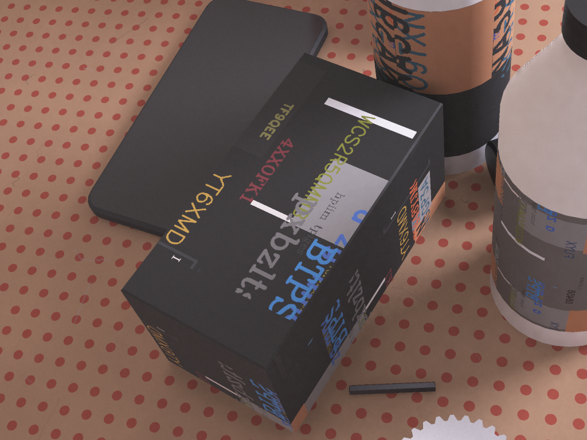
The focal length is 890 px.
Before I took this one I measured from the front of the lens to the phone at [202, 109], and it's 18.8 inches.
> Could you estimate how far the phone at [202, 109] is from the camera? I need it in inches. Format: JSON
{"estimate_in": 18.8}
